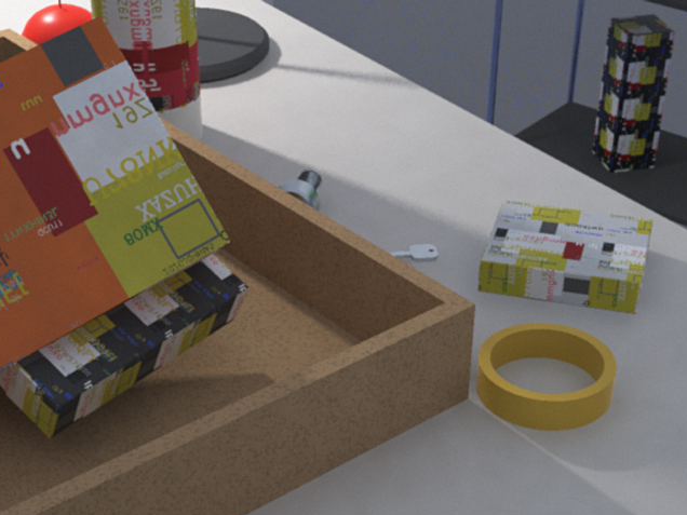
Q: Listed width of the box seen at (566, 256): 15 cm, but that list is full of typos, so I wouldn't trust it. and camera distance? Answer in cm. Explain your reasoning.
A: Physical span ≈ 11.6 cm
Endpoints: (487, 244), (644, 266)
Span in pixels = √((644 − 487)² + (266 − 244)²) = 159 px
Focal length ≈ 1410 px
Distance from the camera = focal length × physical span / span in pixels = 1410 × 11.6 / 159 = 102.9 cm
